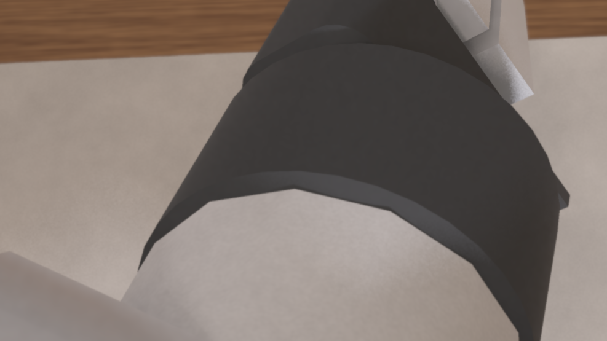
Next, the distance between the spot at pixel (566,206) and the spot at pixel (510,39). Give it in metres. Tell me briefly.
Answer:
Looks like 0.044 m.
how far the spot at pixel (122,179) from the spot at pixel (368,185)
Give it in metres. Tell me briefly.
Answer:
Estimated: 0.285 m.
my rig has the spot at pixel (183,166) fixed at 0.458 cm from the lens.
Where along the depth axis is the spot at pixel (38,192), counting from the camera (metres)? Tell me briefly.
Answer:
Close to 0.452 m.
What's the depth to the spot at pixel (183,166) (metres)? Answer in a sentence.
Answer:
About 0.458 m, going by the photo. Is 0.458 cm a typo?
